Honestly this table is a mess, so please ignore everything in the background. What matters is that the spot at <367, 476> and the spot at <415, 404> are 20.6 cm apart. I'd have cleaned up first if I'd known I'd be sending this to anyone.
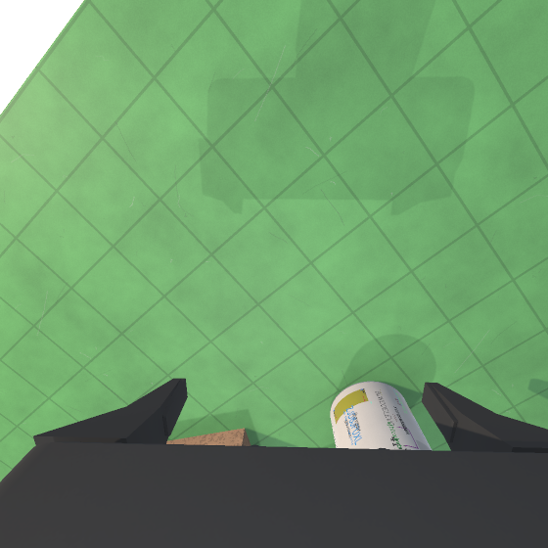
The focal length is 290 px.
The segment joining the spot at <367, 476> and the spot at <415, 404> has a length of 20.6 cm.
